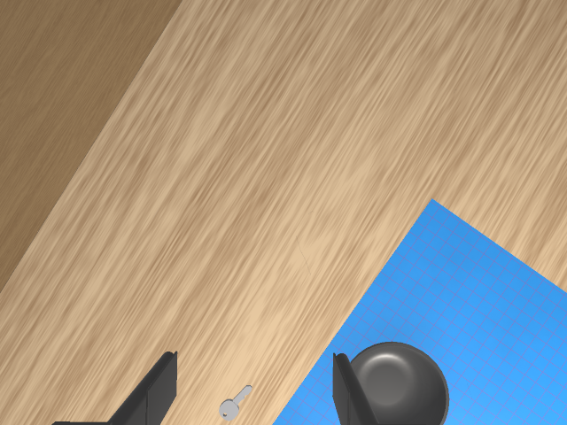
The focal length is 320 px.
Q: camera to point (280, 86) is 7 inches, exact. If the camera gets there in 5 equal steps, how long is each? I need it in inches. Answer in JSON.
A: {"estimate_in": 1.4}
